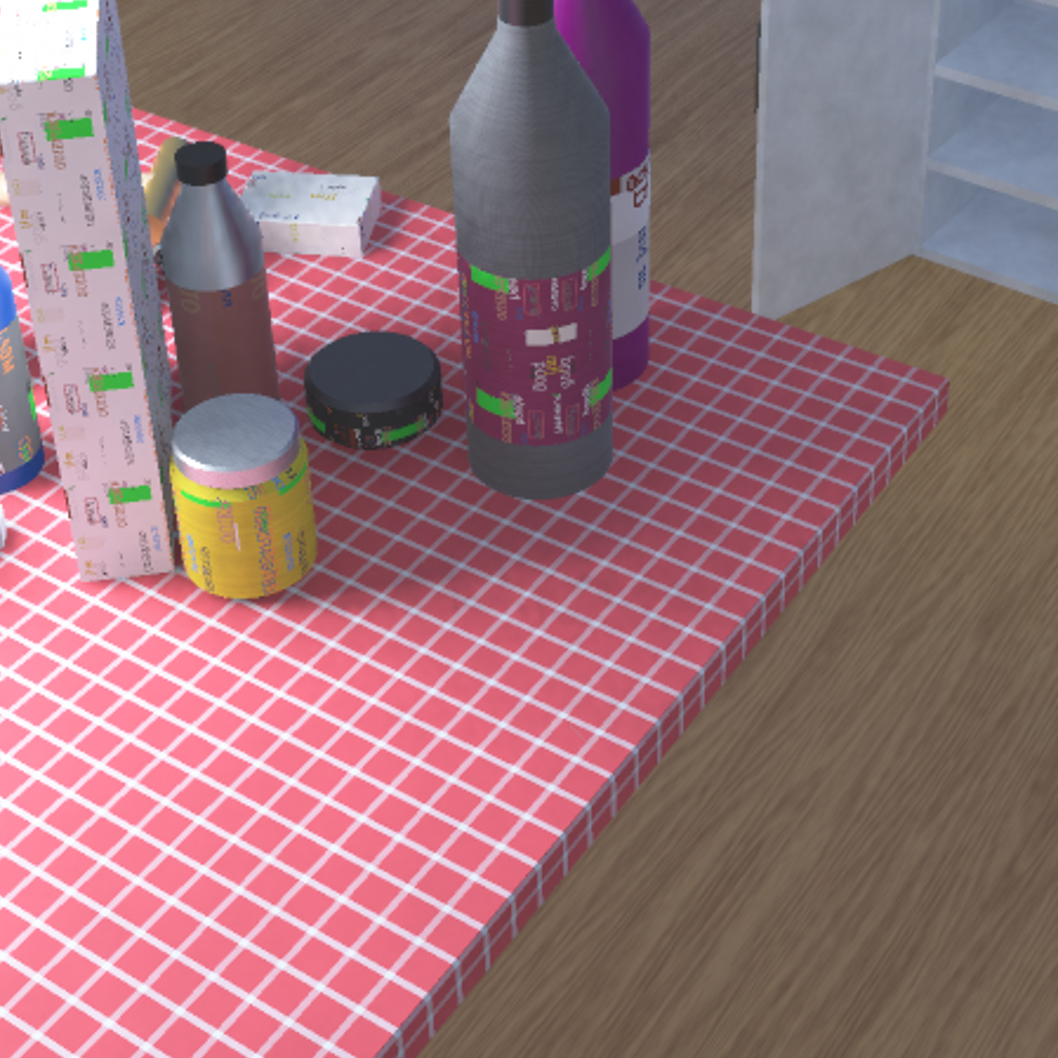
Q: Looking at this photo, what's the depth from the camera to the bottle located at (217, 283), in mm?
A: around 1240 mm
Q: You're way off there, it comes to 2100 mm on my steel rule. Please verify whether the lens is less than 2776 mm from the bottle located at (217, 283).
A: yes
